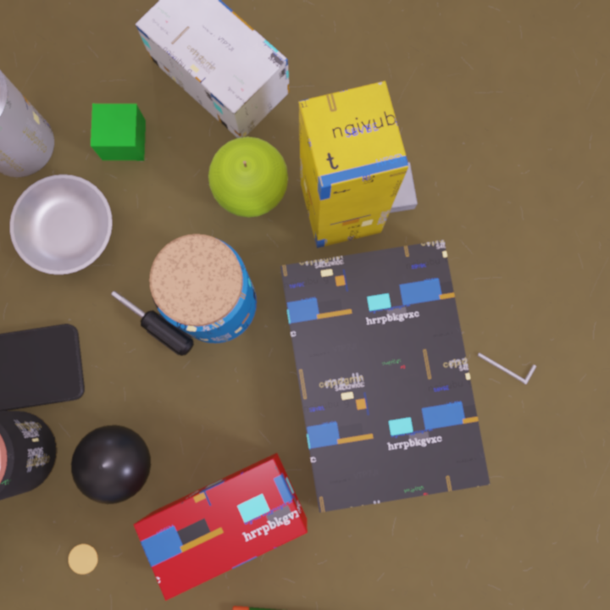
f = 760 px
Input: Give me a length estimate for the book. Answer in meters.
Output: 0.217 meters
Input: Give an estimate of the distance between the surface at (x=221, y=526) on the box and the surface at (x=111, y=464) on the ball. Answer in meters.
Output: 0.104 meters
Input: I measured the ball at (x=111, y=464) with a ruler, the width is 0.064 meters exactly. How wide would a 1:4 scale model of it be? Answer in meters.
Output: 0.016 meters
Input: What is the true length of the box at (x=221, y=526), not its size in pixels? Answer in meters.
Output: 0.126 meters
